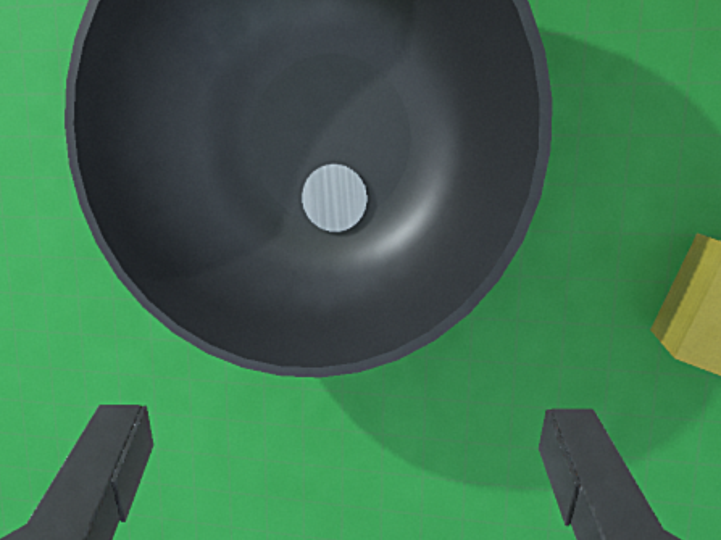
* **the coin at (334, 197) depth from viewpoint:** 225 millimeters
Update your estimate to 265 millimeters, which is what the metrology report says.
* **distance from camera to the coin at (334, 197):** 265 millimeters
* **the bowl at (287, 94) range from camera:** 266 millimeters
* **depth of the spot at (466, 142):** 245 millimeters
